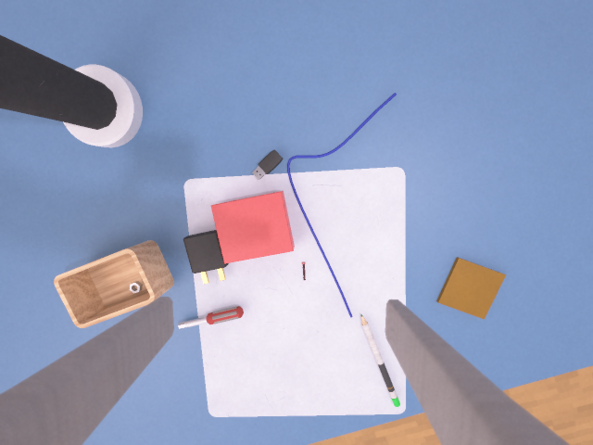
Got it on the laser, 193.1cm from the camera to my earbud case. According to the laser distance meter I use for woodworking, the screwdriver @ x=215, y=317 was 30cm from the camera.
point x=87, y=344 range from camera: 6.7cm
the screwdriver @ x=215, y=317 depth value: 30cm
